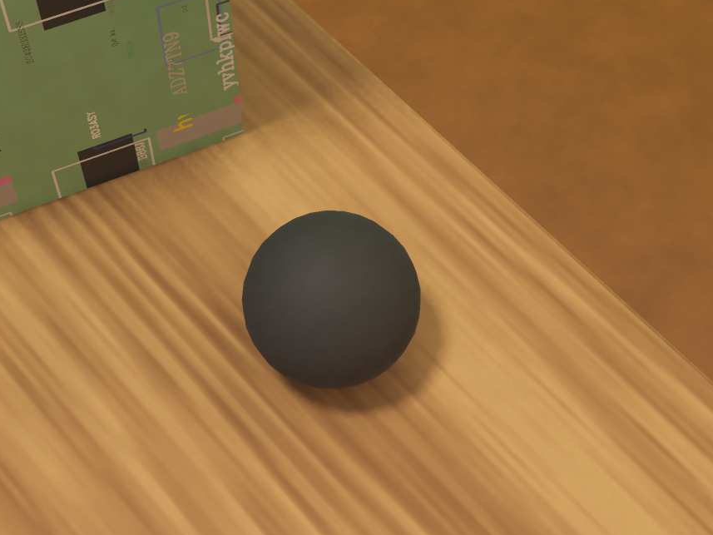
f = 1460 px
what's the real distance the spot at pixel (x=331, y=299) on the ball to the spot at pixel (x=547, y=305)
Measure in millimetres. 73
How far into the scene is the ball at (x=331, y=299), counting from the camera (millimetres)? 337
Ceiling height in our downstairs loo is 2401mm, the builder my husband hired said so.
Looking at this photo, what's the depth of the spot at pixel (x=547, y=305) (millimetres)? 384
